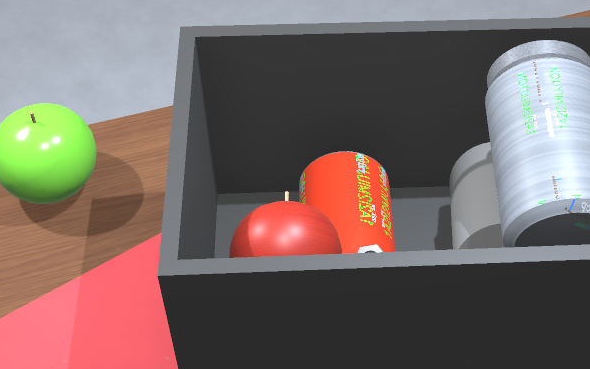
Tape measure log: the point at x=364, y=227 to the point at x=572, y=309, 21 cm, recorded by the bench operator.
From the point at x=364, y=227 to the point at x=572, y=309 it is 21 cm.
